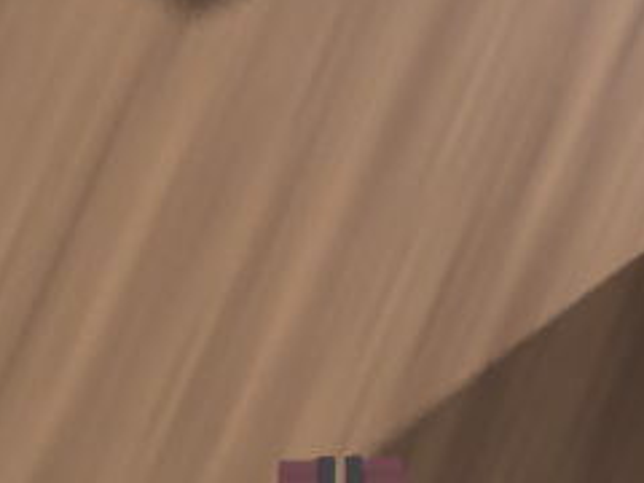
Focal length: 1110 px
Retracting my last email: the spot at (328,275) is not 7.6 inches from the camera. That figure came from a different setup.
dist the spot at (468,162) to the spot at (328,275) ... 1 inch
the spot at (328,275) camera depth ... 6.3 inches
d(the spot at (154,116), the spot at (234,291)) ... 1.1 inches
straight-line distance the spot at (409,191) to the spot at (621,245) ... 1.3 inches
